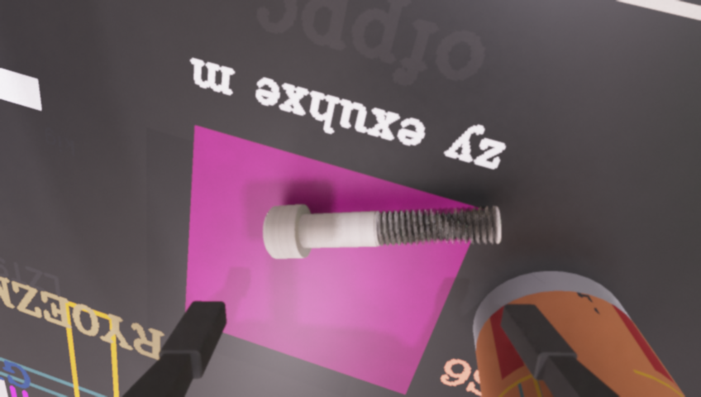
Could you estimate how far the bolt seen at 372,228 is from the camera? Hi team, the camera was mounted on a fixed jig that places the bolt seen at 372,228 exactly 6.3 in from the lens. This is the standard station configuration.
6.3 in
